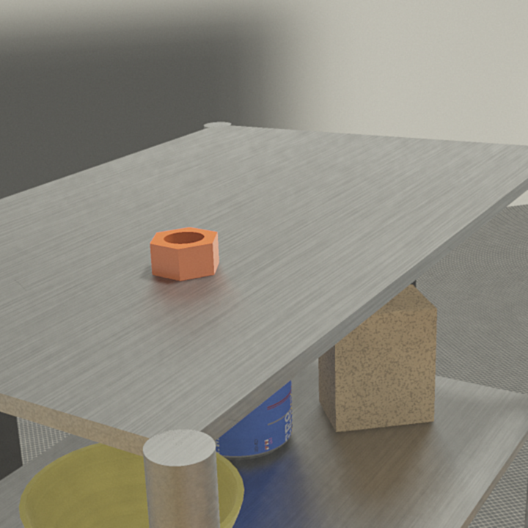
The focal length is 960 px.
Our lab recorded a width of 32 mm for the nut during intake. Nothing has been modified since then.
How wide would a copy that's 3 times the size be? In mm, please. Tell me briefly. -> That comes to 96 millimeters.
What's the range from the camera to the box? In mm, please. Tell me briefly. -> 683 millimeters from the camera.
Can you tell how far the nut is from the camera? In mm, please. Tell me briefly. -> It's 451 millimeters away.
